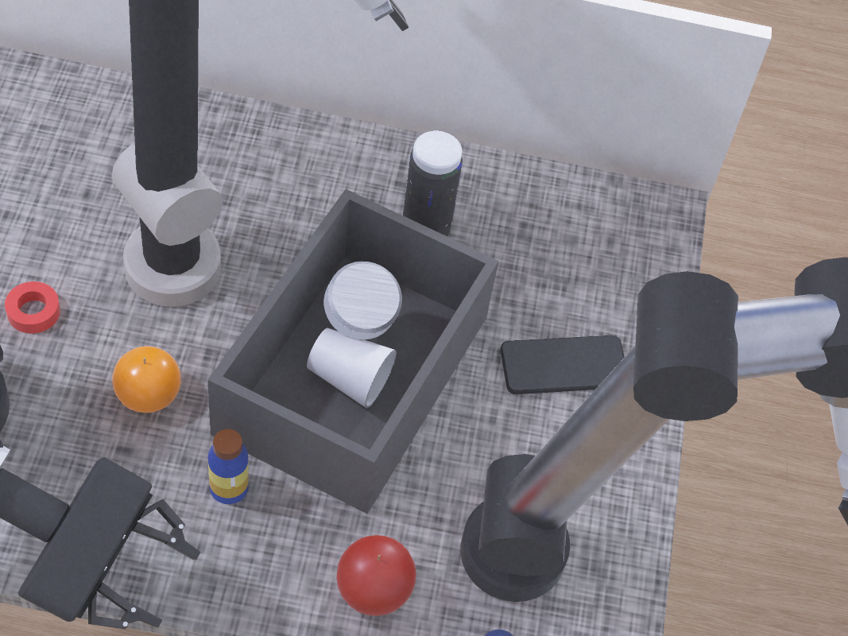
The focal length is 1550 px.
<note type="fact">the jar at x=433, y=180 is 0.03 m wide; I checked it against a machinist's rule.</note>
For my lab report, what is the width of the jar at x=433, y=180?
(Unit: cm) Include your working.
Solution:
Real size = 3.0 cm (from the question)
No estimate is needed, so the answer is 3.0 cm.
